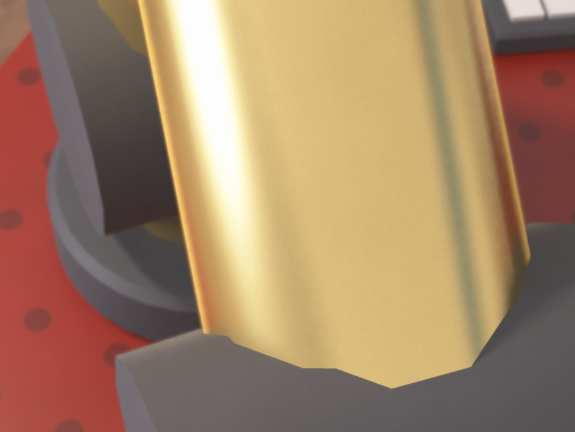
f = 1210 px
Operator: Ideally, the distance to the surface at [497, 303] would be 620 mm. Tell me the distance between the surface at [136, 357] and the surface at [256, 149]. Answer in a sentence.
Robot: They're about 56 mm apart.
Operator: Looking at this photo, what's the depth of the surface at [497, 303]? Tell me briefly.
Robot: 255 mm or so.
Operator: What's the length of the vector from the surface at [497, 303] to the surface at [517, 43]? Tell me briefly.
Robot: About 353 mm.
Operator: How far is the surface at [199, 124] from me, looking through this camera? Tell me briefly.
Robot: Looks like 257 mm.
